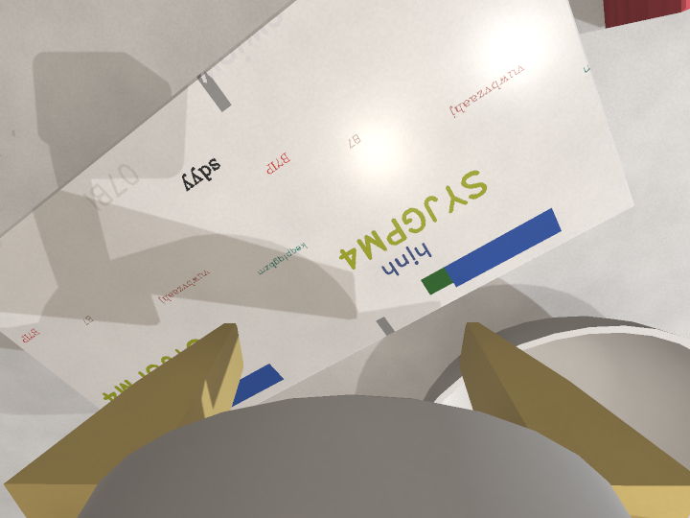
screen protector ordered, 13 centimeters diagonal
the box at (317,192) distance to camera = 11 centimeters
